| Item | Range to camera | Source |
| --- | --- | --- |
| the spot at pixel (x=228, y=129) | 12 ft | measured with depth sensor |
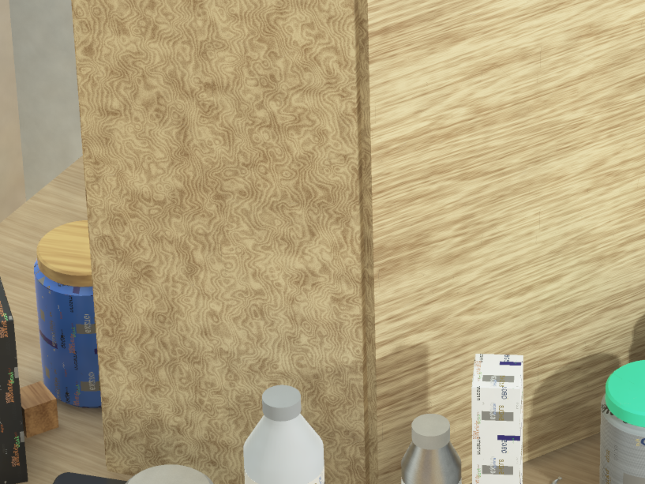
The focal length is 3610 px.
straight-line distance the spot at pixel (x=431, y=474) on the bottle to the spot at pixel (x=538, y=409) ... 0.7 ft
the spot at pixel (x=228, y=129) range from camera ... 12 ft
